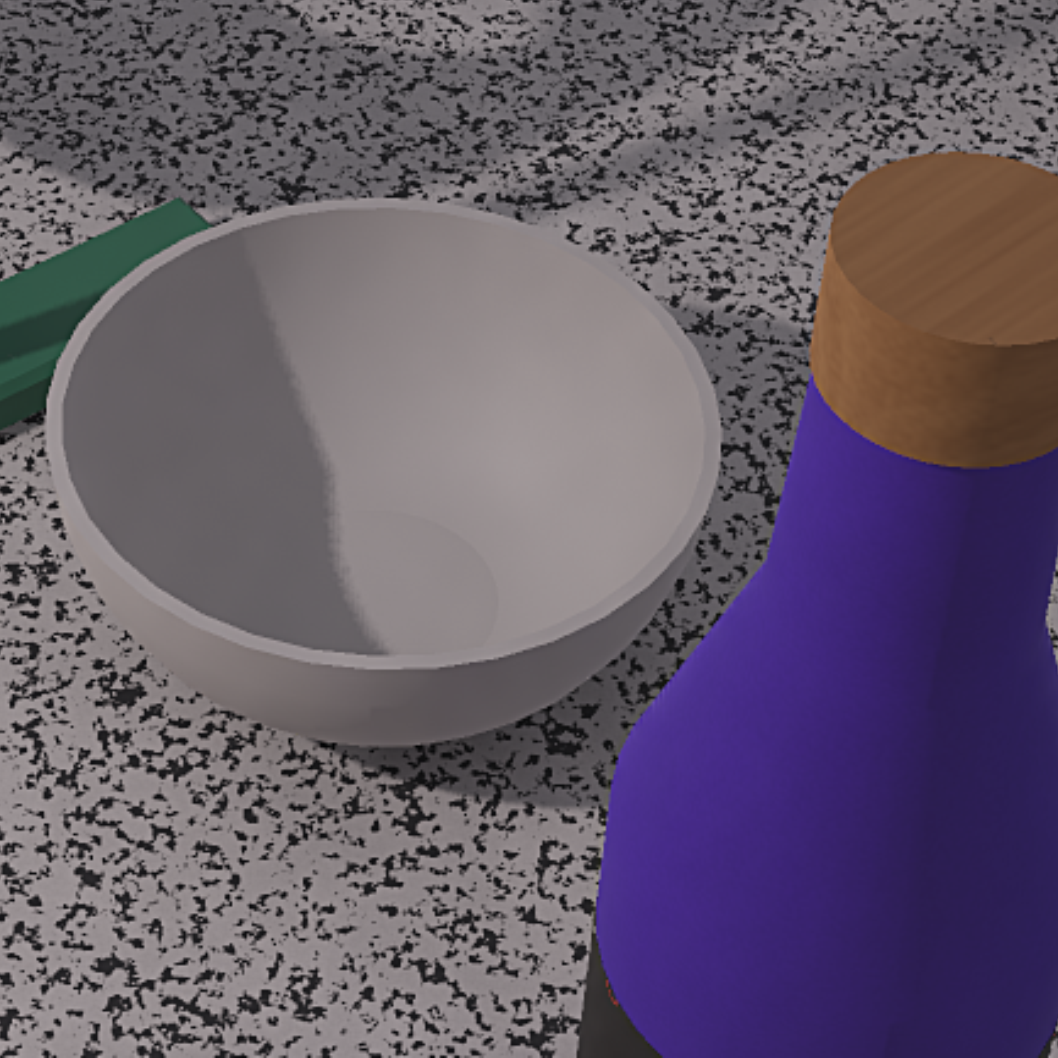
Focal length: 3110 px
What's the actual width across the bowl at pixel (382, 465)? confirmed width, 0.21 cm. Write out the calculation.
0.21 cm can't be right, so I'll go by the picture.
Distance ≈ 54.8 cm
Edges: (57, 361), (681, 569)
Apparent span = sqrt((681 - 57)^2 + (569 - 361)^2) = 658 px
Actual span = distance * apparent span / focal length = 54.8 * 658 / 3110 = 11.6 cm
